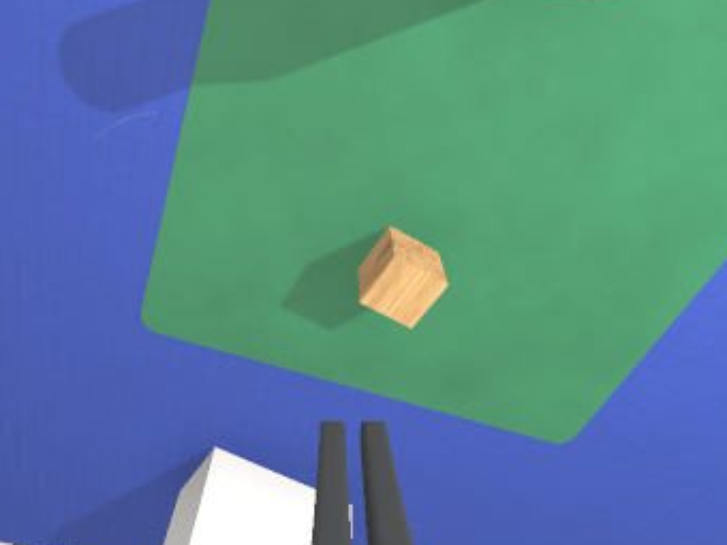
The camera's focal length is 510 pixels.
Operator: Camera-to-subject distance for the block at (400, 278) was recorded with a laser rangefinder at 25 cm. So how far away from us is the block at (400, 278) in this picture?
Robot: 25 cm.
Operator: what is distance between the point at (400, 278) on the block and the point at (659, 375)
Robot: 19 cm.
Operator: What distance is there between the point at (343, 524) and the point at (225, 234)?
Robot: 18 cm.
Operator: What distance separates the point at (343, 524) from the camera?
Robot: 11 cm.
